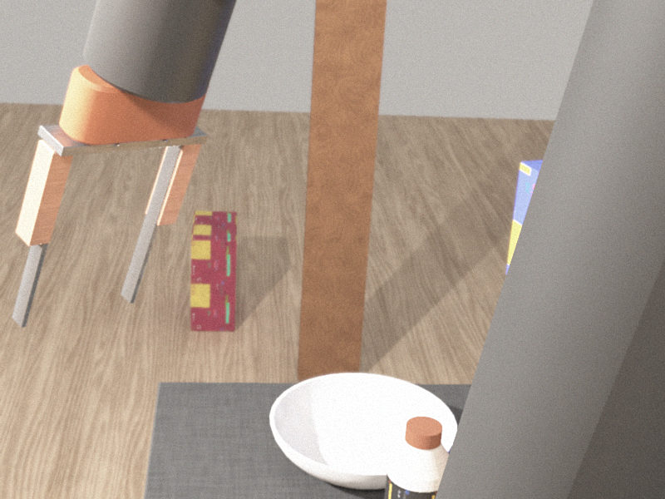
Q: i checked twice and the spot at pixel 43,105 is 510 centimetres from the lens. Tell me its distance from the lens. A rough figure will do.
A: It's 510 centimetres away.
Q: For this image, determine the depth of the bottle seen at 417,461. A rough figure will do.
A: That's 83 centimetres.
